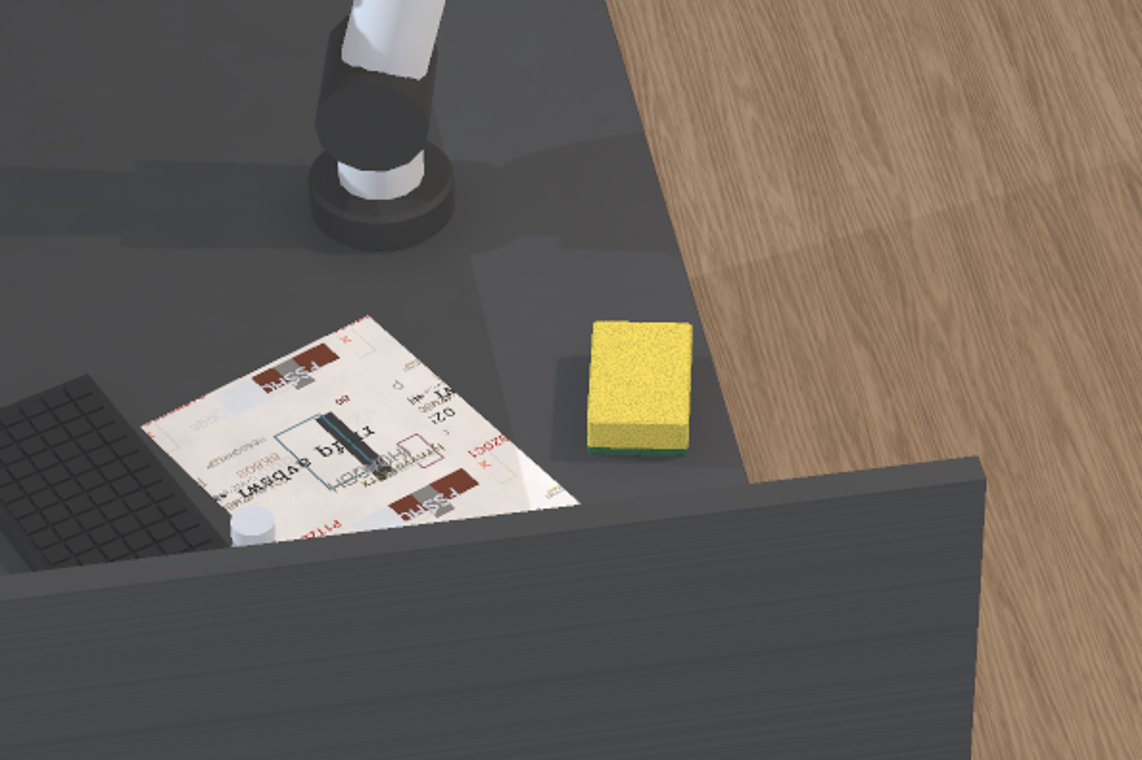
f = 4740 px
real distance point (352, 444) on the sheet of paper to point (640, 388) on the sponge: 0.22 meters
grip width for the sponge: 0.07 meters
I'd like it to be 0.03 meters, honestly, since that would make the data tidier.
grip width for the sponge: 0.07 meters
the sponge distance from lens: 3.52 meters
